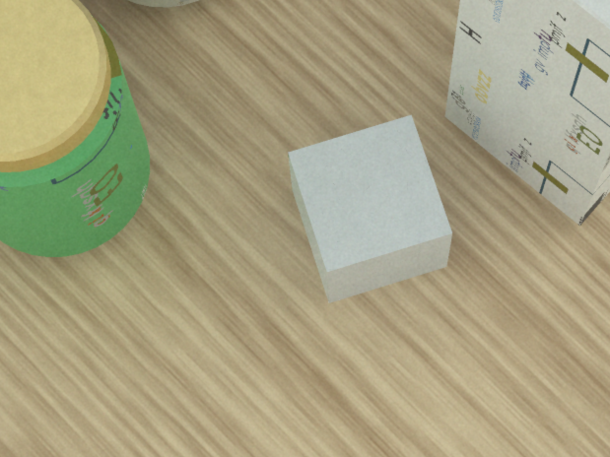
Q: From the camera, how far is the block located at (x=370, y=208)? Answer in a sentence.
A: The camera depth at the block located at (x=370, y=208) is 656 millimeters.
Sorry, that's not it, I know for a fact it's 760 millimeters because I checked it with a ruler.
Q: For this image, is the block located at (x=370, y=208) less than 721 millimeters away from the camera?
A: no
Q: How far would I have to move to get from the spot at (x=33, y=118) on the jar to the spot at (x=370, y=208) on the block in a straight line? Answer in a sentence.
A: As the crow flies, the spot at (x=33, y=118) on the jar to the spot at (x=370, y=208) on the block is 145 millimeters.
